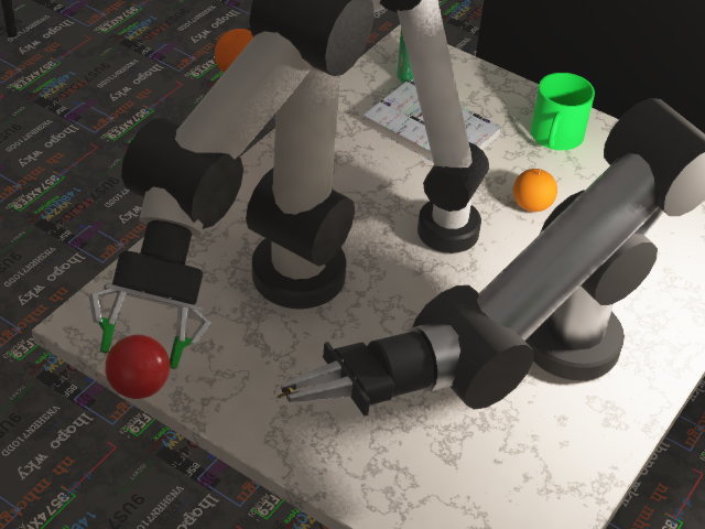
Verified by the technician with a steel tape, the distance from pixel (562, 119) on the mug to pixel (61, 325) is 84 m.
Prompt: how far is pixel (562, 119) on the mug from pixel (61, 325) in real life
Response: I think there's been a mix-up: it looks like 84 cm, not 84 m.

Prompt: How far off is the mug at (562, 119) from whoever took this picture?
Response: approximately 201 cm

